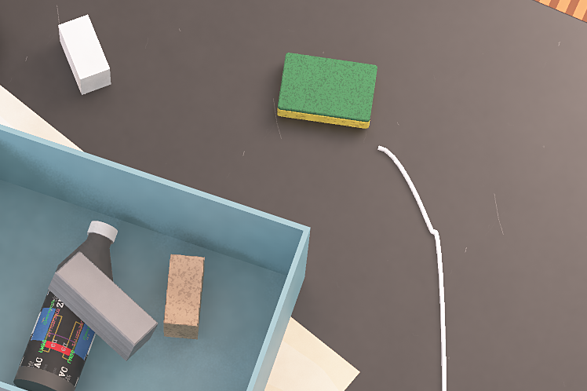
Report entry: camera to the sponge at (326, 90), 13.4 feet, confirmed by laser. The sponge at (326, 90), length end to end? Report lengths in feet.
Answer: Approx. 0.4 feet.
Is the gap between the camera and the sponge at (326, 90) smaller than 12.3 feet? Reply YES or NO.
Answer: NO.
